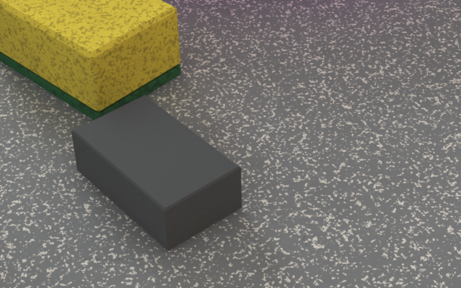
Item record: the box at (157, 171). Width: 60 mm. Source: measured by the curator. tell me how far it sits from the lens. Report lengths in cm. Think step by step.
Physical span = 6.0 cm (given)
Edge pixels: (121, 208), (191, 130)
Span in pixels = √((191 - 121)² + (208 - 130)²) = 105 px
Focal length ≈ 1010 px
Distance = focal length × physical span / span in pixels = 1010 × 6.0 / 105 = 57.7 cm
